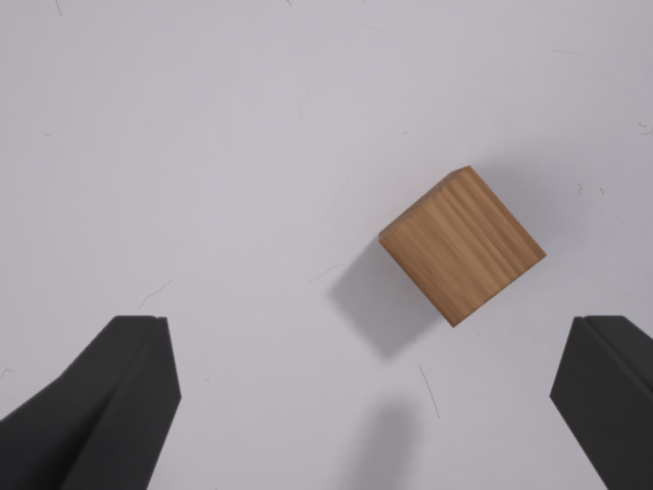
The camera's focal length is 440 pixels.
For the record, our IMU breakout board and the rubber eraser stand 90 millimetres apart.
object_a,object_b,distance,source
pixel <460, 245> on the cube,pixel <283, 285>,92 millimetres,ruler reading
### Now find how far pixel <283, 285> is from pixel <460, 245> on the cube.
92 millimetres

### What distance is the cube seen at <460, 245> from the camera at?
162 millimetres from the camera.

